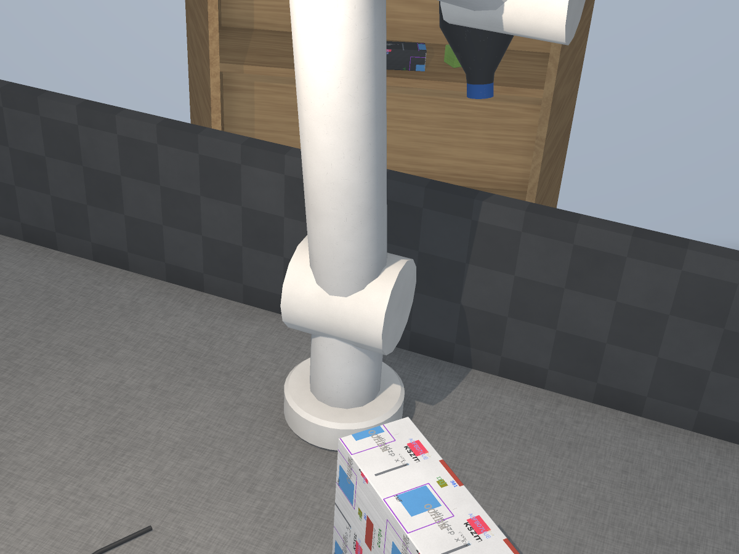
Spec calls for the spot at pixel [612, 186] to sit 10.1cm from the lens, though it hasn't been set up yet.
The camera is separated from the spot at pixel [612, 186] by 299.4cm.
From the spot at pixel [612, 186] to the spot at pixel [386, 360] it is 209.5cm.
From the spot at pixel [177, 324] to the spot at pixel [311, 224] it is 33cm.
